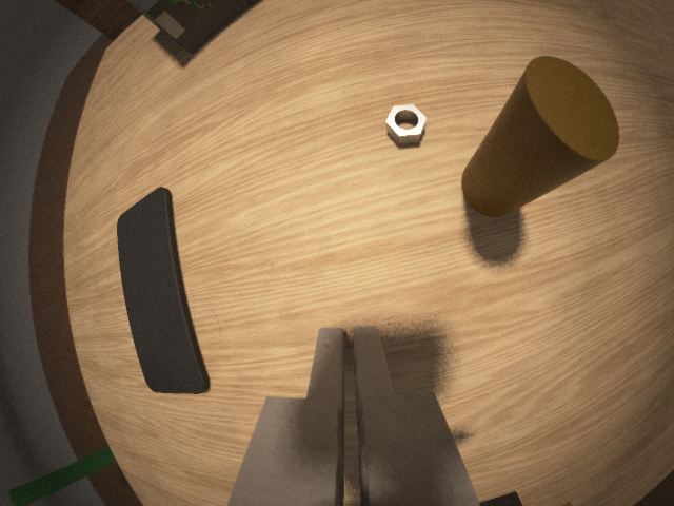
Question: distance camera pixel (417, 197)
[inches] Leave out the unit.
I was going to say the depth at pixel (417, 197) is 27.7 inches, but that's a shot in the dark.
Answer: 5.1

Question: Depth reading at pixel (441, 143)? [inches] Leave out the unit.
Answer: 5.1

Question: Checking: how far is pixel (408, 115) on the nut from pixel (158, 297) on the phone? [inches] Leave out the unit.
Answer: 7.9

